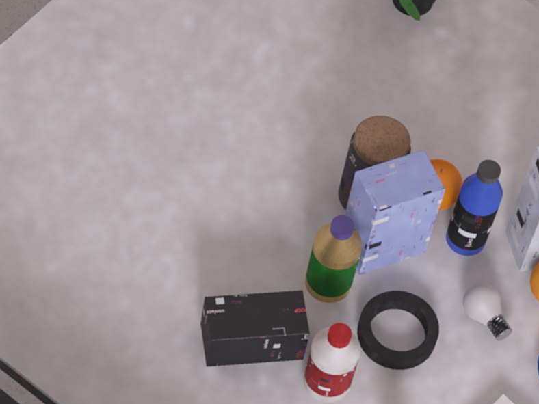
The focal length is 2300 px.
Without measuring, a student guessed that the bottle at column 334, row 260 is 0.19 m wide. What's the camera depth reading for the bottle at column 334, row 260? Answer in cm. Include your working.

Actual size ≈ 6.1 cm
Edges: (311, 253), (357, 264)
Size in pixels = √((357 - 311)² + (264 - 253)²) = 47 px
Distance = focal length × actual size / size in pixels = 2300 × 6.1 / 47 = 298.5 cm
